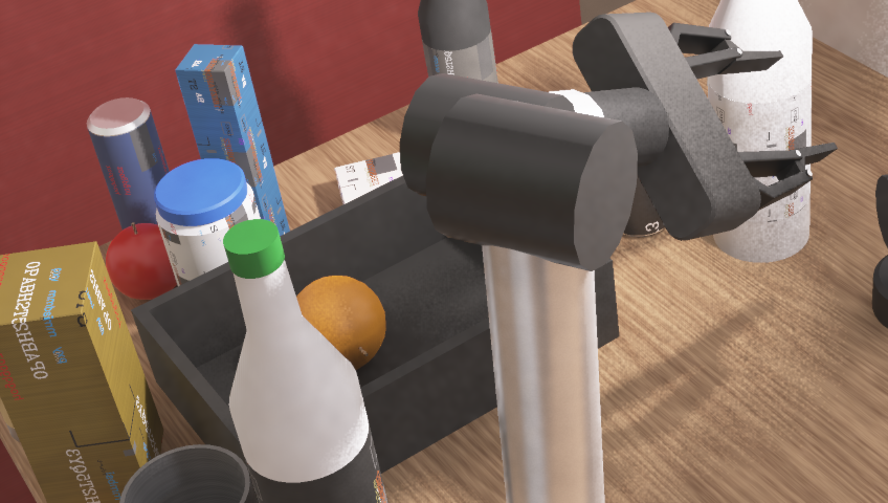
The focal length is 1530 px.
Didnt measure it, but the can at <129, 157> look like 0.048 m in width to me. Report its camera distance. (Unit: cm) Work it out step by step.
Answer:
True size ≈ 5.1 cm
Edge pixels: (103, 172), (163, 152)
Size in the image = √((163 − 103)² + (172 − 152)²) = 63 px
Depth = focal length × true size ÷ size in the image = 1530 × 5.1 ÷ 63 = 123.9 cm
